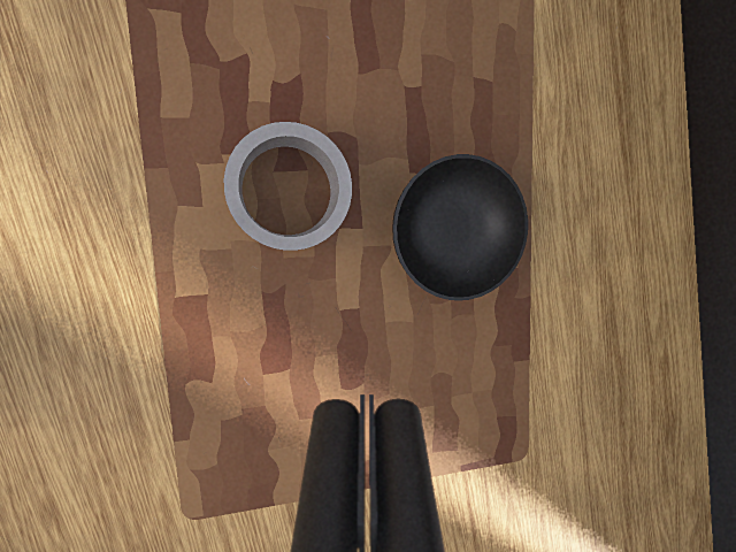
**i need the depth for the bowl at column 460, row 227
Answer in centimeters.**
41.1 centimetres

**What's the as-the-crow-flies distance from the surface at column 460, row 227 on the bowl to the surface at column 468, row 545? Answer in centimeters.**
34.4 centimetres

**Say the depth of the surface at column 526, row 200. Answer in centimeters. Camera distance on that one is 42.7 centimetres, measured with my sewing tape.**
42.7 centimetres

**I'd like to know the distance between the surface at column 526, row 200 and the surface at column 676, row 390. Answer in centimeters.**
30.2 centimetres

